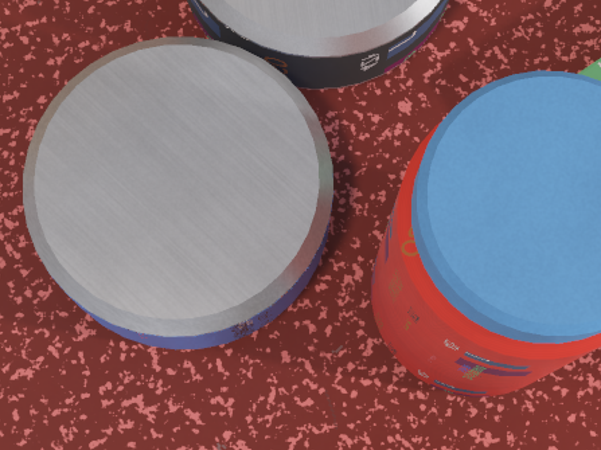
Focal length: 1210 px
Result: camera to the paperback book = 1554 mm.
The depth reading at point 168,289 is 319 mm.
